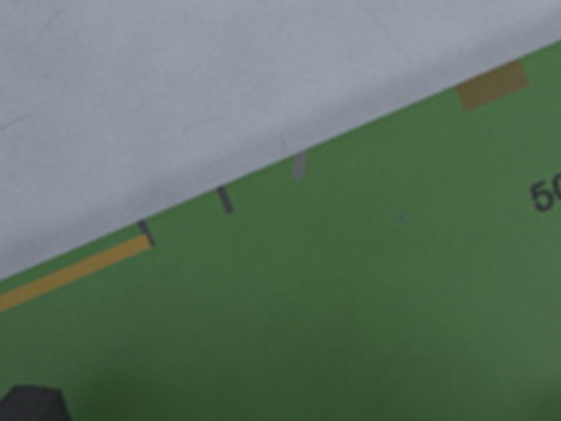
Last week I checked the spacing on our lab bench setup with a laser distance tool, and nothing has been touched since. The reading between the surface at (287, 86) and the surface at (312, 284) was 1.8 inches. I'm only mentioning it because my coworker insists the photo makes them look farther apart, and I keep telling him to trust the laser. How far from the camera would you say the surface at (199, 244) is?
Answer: 4.6 inches.
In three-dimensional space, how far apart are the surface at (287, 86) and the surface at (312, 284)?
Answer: 1.8 inches.
